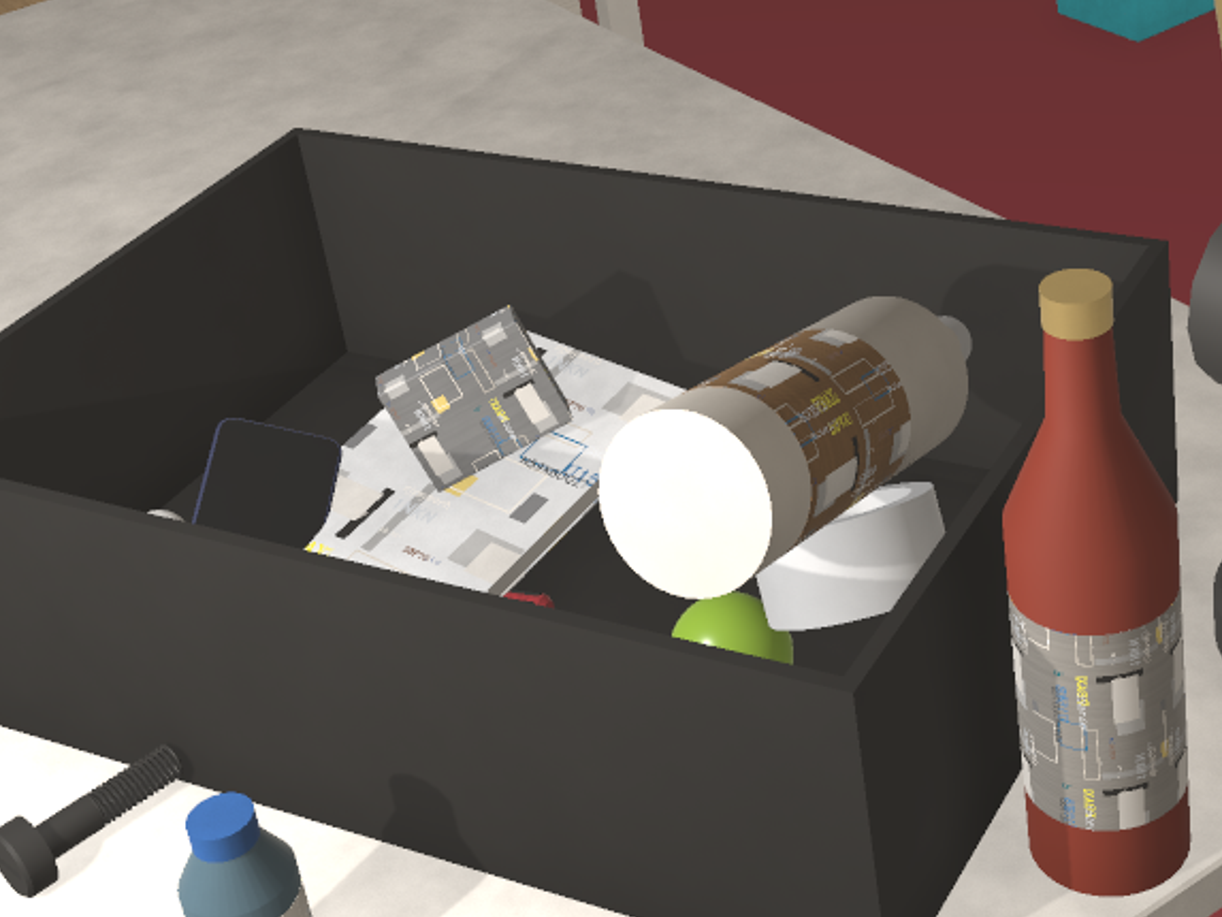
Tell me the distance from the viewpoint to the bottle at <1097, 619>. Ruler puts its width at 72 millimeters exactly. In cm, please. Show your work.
True size = 7.2 cm (from the question)
Opposite edges: (1009, 589), (1177, 576)
Size in pixels = sqrt((1177 - 1009)**2 + (589 - 576)**2) = 169 px
Focal length ~ 2290 px
Distance = focal length * true size / size in pixels = 2290 * 7.2 / 169 = 97.6 cm
